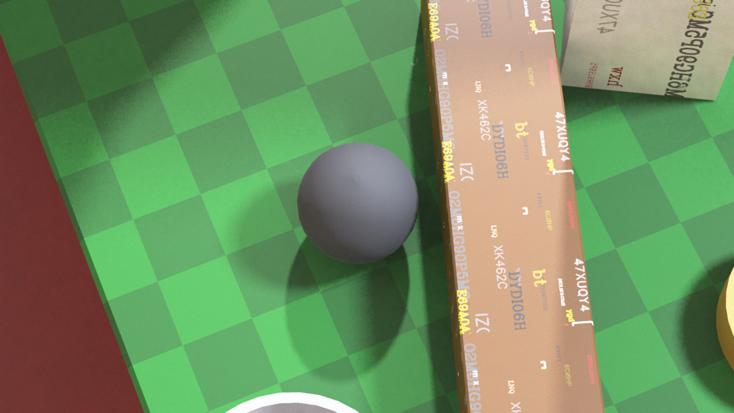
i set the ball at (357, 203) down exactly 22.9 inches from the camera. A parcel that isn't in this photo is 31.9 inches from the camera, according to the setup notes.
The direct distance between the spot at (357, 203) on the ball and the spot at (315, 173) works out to 0.8 inches.
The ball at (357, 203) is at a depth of 22.9 inches.
